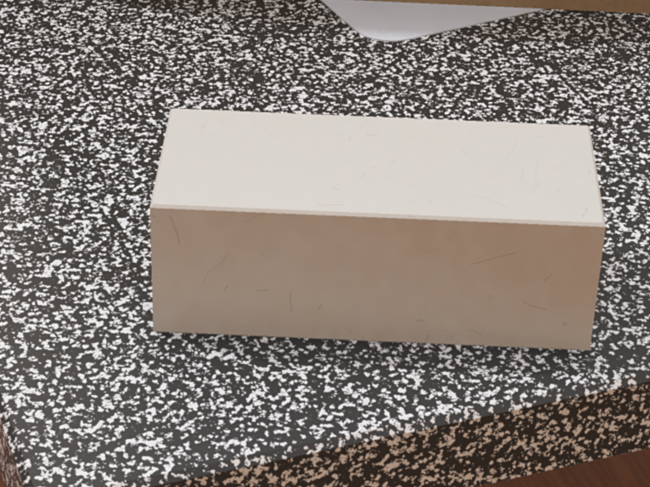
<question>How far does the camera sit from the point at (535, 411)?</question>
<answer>53.4cm.</answer>
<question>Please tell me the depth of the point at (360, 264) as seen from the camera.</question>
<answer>53.7cm.</answer>
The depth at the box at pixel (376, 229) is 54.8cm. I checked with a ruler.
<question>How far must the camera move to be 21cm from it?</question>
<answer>33.8cm.</answer>
